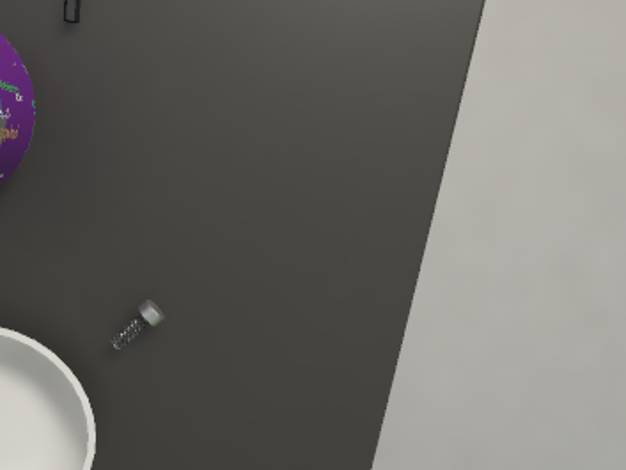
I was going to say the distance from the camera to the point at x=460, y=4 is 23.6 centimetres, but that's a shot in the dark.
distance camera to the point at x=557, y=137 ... 120.4 centimetres
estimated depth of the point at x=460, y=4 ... 28.7 centimetres
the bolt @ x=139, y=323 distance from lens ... 27.2 centimetres
